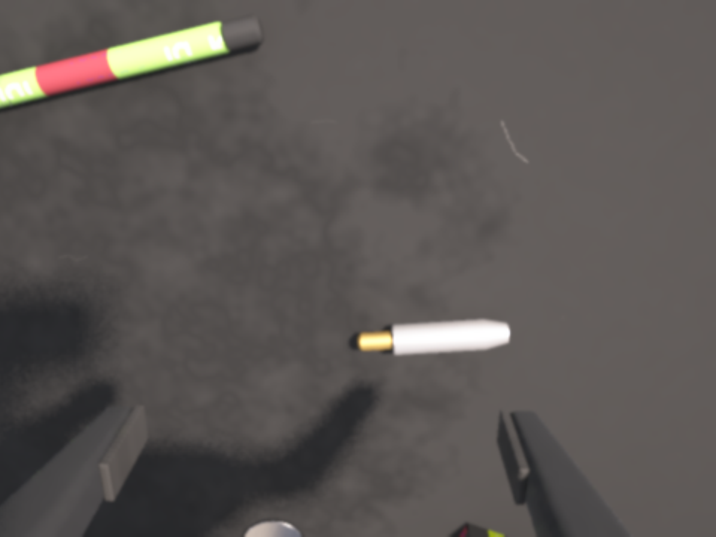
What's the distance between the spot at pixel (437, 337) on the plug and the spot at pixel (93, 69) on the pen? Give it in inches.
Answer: 4.8
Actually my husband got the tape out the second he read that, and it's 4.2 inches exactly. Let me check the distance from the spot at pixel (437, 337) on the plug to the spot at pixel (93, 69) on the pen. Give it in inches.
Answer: 4.2
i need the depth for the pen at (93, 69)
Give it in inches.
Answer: 5.7
